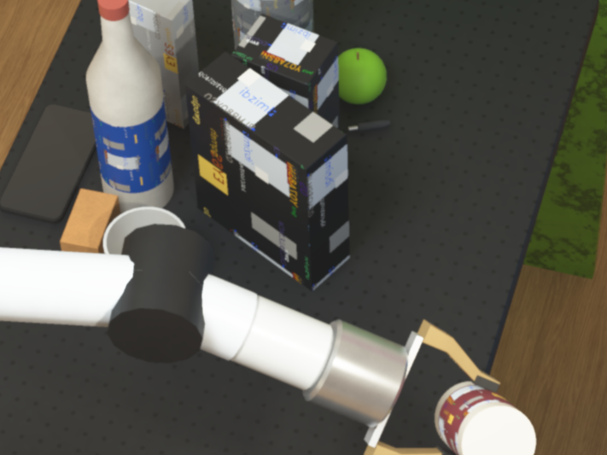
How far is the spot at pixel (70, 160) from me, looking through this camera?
8.5 feet.

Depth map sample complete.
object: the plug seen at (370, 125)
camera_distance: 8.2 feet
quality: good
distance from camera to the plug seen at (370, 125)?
8.2 feet.

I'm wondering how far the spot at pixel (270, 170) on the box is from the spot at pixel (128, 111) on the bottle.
0.5 feet.

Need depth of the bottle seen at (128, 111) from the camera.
7.6 feet.

